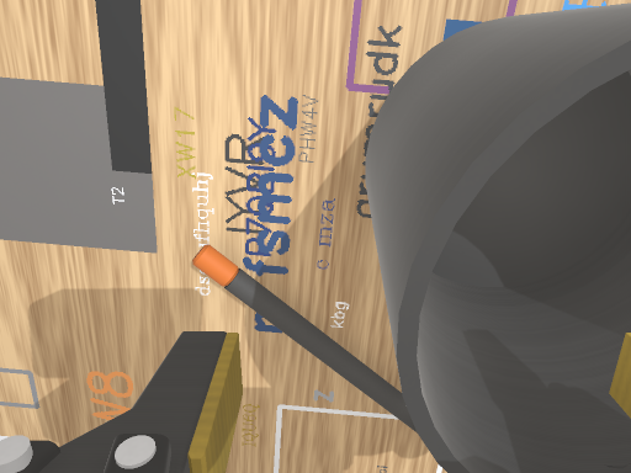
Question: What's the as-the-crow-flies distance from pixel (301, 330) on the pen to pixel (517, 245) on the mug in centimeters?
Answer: 8 cm.

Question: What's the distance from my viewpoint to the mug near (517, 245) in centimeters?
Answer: 15.7 cm.

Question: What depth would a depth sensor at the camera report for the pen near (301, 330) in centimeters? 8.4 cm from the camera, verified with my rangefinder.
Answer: 8.4 cm.

